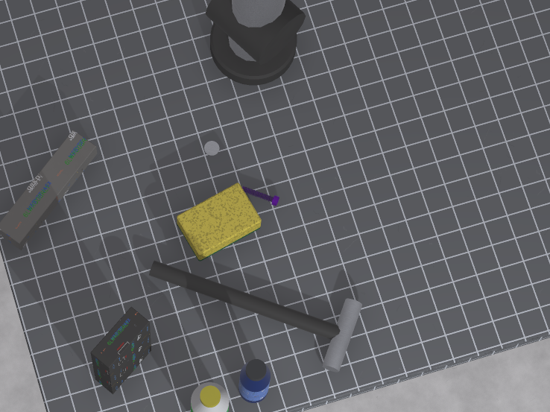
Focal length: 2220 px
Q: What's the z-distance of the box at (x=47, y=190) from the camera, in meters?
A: About 3.4 m.
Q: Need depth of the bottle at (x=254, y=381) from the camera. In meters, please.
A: About 3.23 m.
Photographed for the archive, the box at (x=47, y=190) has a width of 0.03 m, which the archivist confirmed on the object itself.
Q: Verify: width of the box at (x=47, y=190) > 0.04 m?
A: No.
